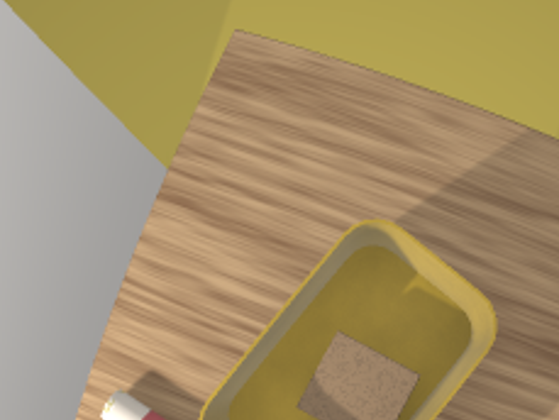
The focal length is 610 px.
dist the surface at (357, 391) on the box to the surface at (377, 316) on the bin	6.3 cm.
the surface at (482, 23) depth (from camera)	136.2 cm.
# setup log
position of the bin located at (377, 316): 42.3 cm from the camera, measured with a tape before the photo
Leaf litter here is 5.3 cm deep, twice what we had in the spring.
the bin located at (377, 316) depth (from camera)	42.3 cm.
